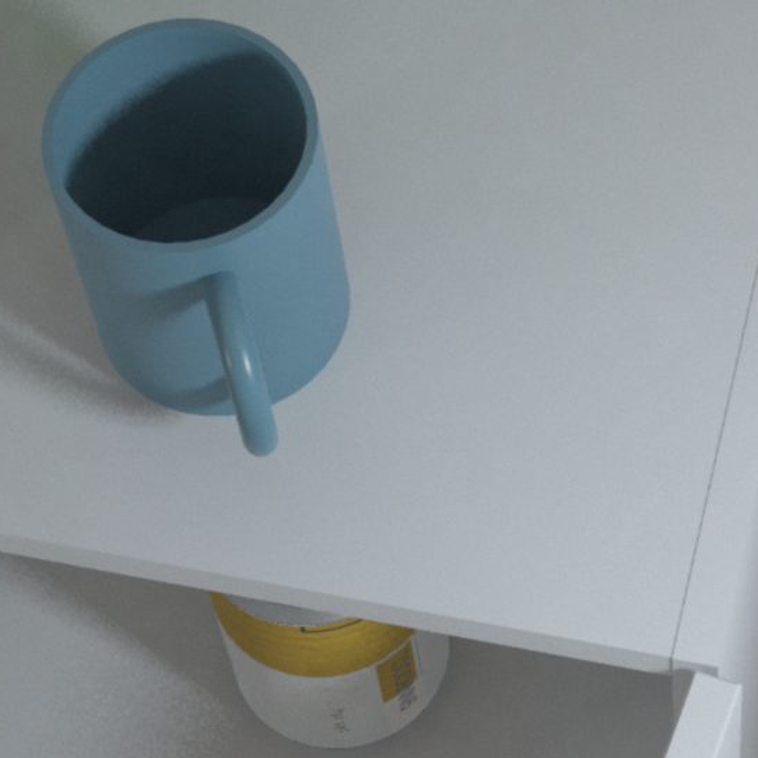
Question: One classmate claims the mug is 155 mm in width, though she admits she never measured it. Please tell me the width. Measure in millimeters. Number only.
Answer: 73

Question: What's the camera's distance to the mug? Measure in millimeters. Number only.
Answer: 956

